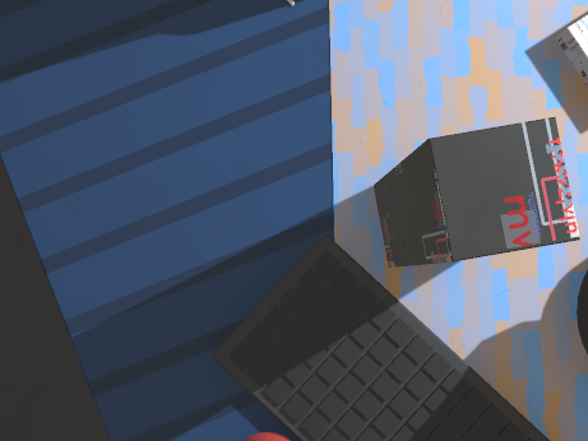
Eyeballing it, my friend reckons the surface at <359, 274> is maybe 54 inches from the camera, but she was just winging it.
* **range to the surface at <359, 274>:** 23.9 inches
